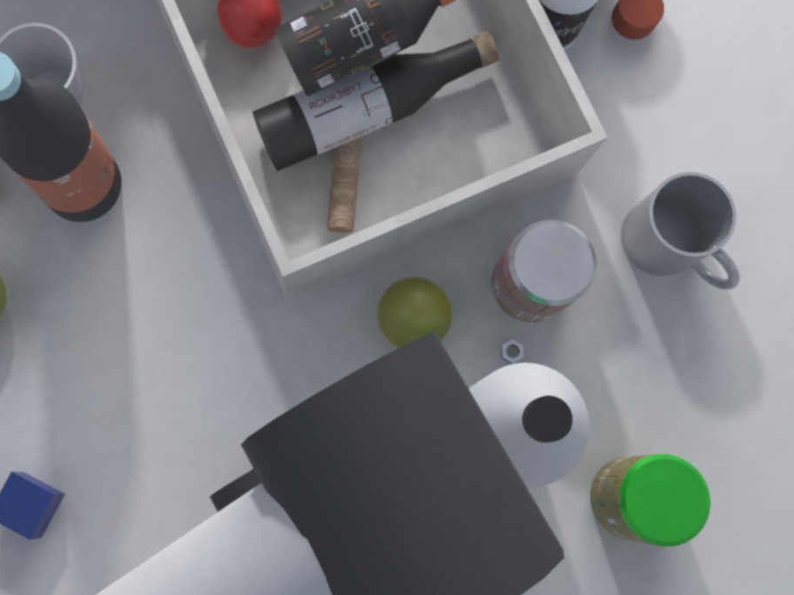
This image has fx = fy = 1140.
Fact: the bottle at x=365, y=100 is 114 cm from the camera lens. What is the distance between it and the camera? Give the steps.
Distance ≈ 114.0 cm, as given
Answer: 114.0 cm
